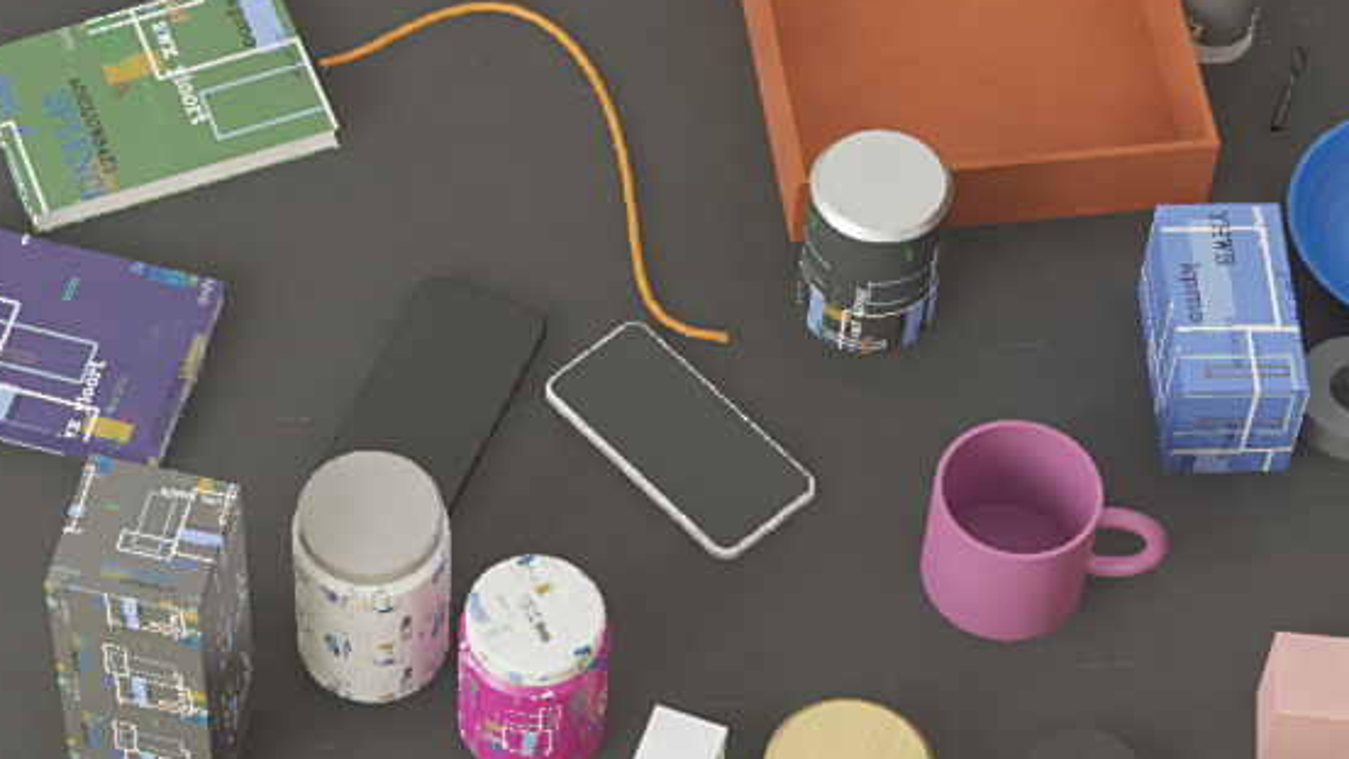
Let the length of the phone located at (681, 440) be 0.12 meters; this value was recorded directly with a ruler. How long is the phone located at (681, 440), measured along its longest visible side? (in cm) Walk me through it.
True size: about 12.0 cm (from the question)
There's nothing to calculate: the length is 12.0 cm.
